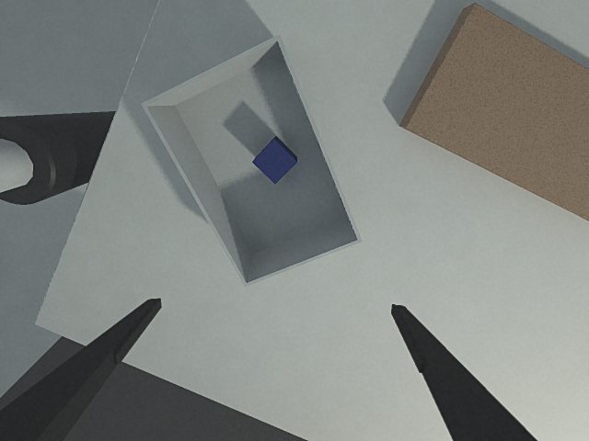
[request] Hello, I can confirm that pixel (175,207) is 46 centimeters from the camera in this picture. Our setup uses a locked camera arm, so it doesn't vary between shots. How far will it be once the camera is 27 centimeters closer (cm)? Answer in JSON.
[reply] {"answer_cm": 19}
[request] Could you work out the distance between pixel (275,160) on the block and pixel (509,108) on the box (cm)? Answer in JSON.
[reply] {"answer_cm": 28.8}
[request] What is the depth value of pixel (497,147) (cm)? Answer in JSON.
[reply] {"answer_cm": 40.2}
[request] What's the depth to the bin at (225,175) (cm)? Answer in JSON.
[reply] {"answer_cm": 44}
